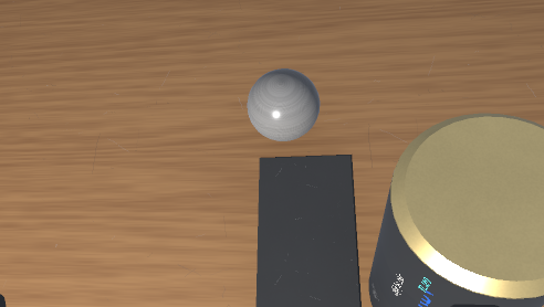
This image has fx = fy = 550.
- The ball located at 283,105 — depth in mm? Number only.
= 308
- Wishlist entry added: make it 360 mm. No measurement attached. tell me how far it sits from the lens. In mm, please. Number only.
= 308
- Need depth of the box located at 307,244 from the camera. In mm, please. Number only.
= 267
